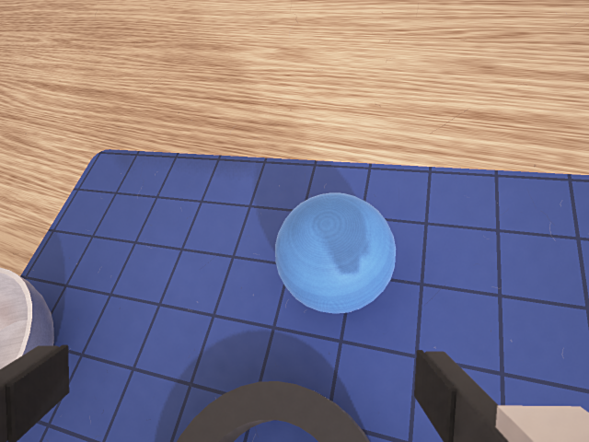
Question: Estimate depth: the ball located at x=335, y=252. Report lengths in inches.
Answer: 6.6 in

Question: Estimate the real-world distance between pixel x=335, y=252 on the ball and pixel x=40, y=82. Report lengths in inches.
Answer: 17.8 in

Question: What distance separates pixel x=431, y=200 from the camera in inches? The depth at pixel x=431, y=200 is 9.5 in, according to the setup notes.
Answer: 9.5 in

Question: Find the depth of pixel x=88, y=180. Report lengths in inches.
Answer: 12.7 in

